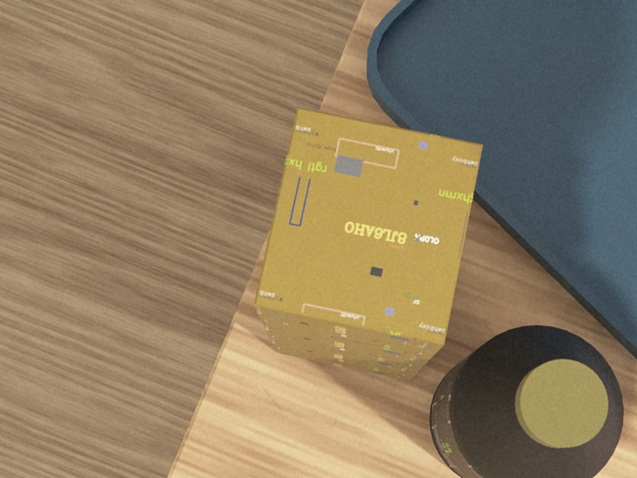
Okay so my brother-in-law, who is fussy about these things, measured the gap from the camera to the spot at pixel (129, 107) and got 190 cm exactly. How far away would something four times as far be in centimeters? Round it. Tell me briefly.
That would be 760 cm.
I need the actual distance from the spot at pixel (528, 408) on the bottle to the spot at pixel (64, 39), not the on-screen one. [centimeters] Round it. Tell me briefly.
Straight line: 145 cm.
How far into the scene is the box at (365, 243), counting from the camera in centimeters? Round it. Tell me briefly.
It's 59 cm away.
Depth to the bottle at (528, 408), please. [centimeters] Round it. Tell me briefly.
It's 60 cm away.
